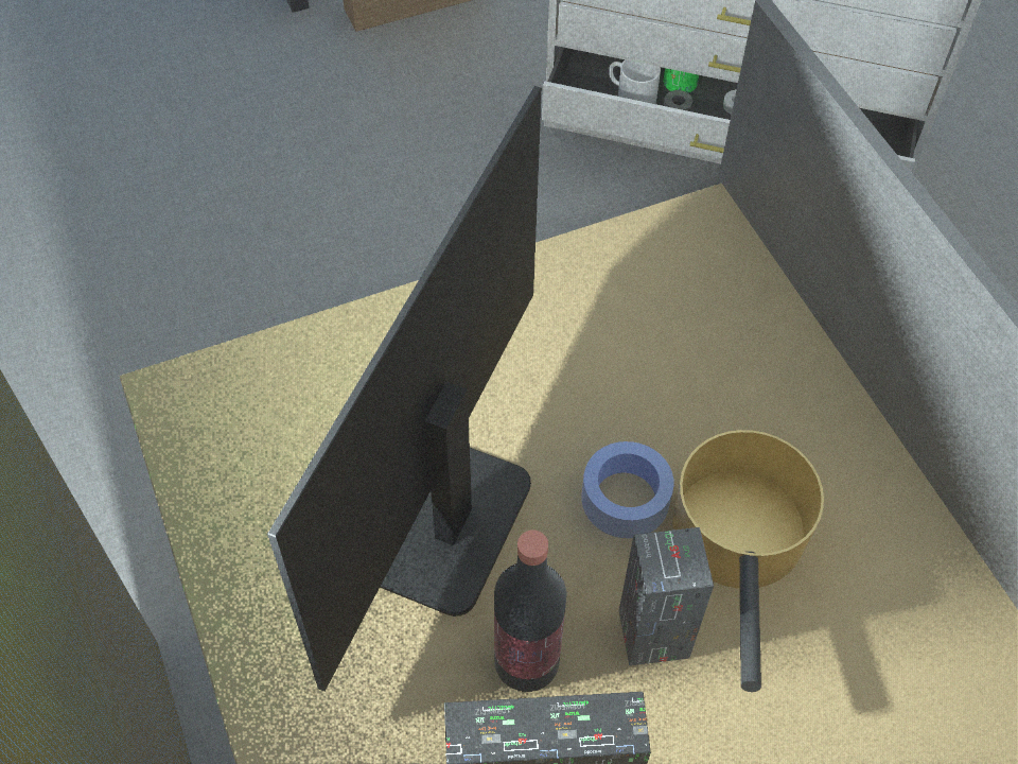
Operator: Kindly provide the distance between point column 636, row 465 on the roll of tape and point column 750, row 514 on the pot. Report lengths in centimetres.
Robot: Looks like 15 cm.
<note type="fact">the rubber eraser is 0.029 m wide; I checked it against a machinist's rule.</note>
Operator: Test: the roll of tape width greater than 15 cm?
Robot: No
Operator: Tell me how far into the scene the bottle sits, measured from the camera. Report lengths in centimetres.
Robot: It's roughly 129 cm from the lens.
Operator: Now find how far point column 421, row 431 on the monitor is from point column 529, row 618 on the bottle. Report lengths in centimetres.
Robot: It comes to 23 cm.
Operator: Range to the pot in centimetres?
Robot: Around 158 cm.
